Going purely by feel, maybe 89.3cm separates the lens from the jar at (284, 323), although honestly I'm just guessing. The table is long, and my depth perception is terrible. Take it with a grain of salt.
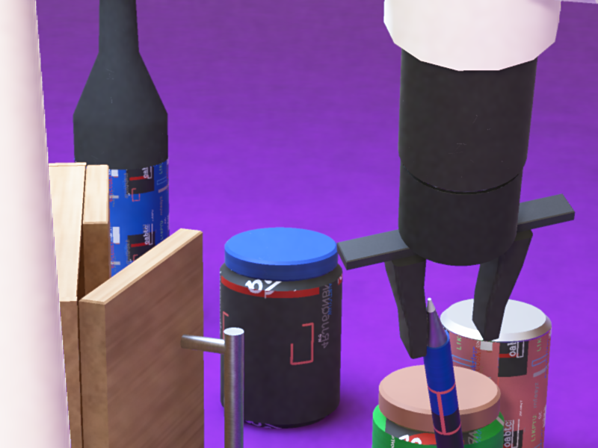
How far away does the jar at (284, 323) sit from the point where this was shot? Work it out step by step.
Real size ≈ 8.7 cm
Endpoints: (220, 328), (341, 328)
Size in the image = 341 − 220 = 121 px
Focal length ≈ 1520 px
Depth = focal length × real size ÷ size in the image = 1520 × 8.7 ÷ 121 = 109.3 cm
